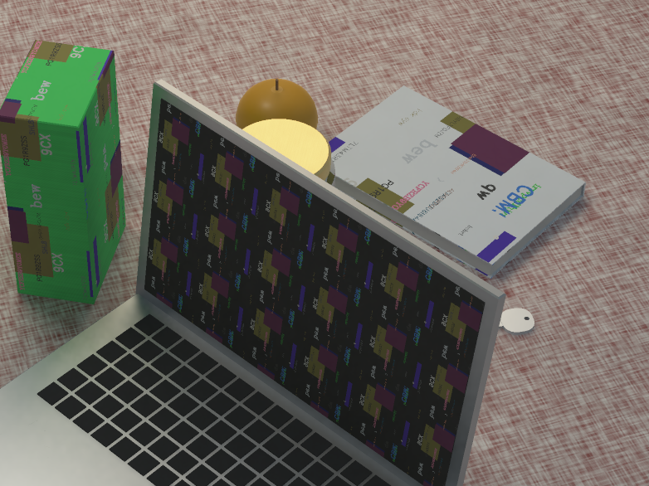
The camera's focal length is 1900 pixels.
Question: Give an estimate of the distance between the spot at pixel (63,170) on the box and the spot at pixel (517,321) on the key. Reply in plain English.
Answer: Straight-line distance, the spot at pixel (63,170) on the box to the spot at pixel (517,321) on the key: 0.36 metres.

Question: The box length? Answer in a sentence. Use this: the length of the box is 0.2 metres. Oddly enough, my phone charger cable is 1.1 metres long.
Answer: Along its longest axis, the box measures 0.2 metres.

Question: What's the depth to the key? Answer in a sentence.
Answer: The distance between the lens and the key is 1.46 metres.

